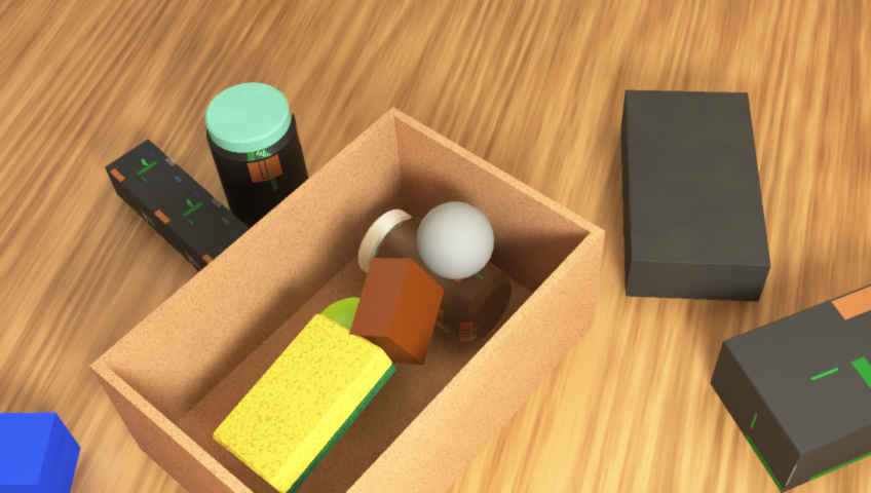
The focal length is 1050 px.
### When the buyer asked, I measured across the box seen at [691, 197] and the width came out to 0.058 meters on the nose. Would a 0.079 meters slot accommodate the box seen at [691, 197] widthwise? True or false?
True.

